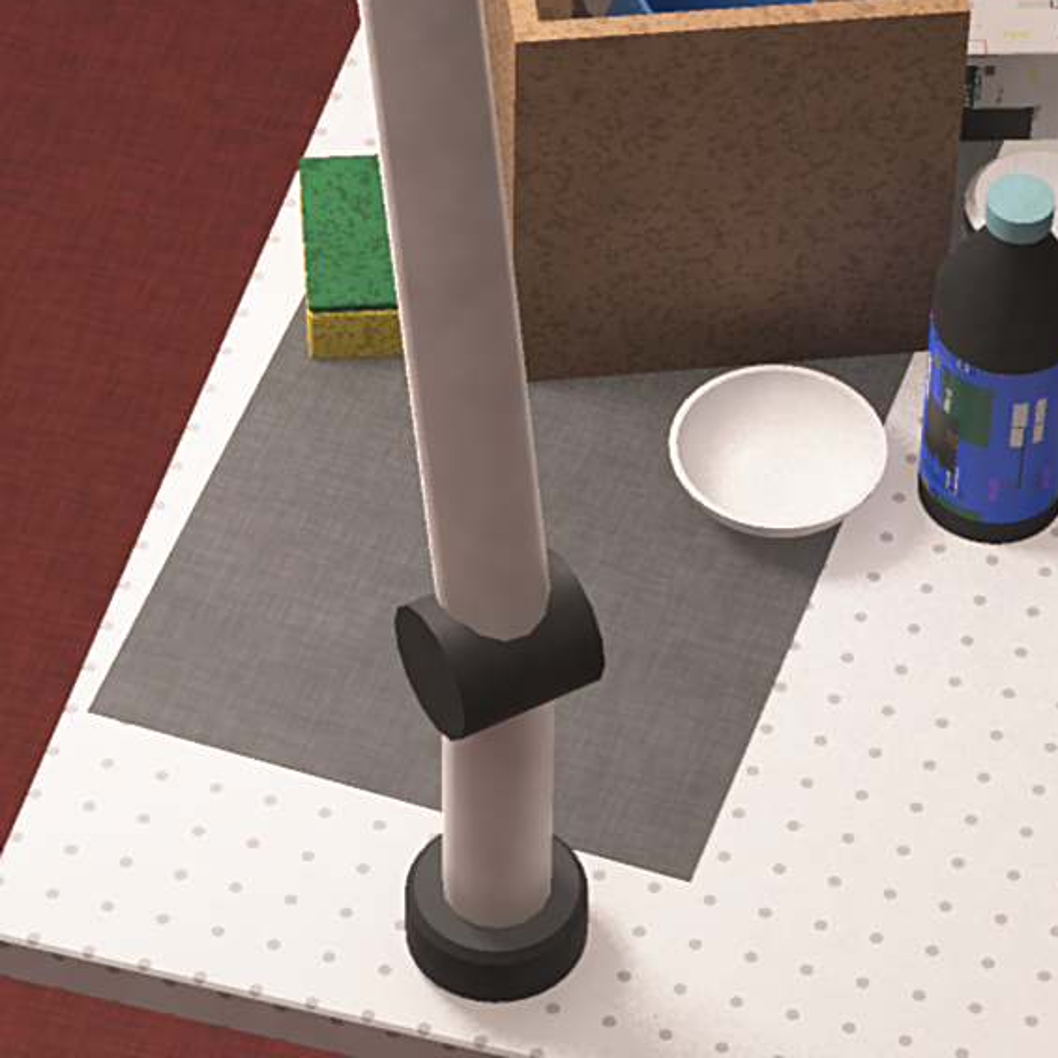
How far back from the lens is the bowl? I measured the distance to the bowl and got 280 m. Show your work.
280 m can't be right, so I'll go by the picture.
Real size ≈ 9.7 cm
Edge pixels: (671, 451), (886, 451)
Apparent size = 886 − 671 = 215 px
Focal length ≈ 6100 px
Depth = focal length × real size ÷ apparent size = 6100 × 9.7 ÷ 215 = 275.2 cm
